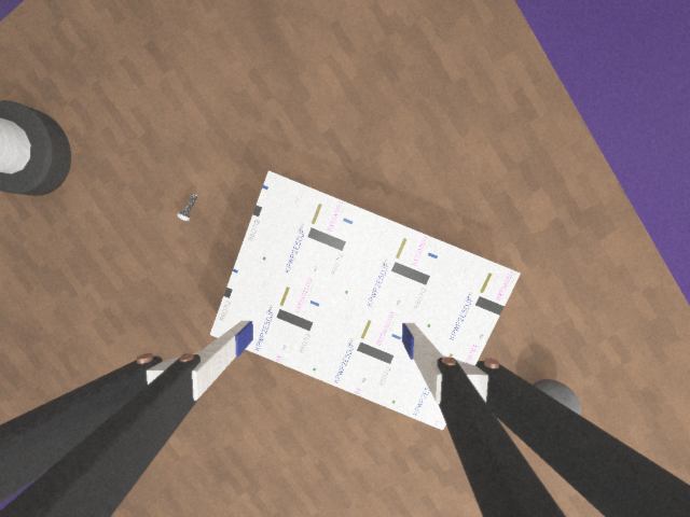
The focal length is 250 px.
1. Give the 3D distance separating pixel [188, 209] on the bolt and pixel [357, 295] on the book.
7.7 inches
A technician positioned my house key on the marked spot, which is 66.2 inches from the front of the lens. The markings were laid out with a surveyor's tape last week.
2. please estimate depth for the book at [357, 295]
9.4 inches
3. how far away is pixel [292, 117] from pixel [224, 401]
12.5 inches
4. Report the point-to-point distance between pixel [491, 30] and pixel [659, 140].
59.8 inches
